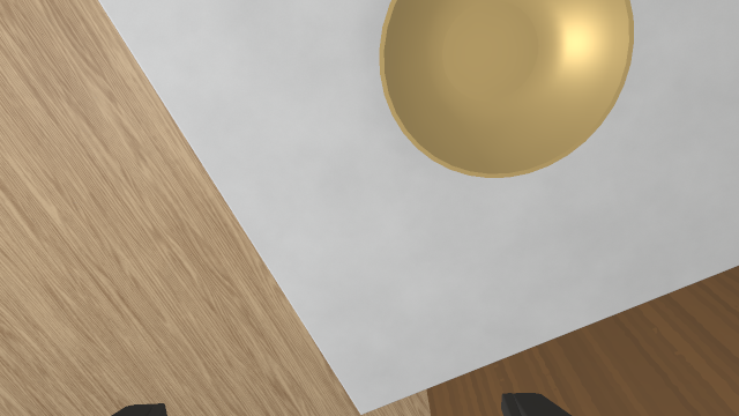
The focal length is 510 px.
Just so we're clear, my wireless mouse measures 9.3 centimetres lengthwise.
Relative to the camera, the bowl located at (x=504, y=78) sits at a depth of 35.9 centimetres.
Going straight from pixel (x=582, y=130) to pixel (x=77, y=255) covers 144.6 centimetres.
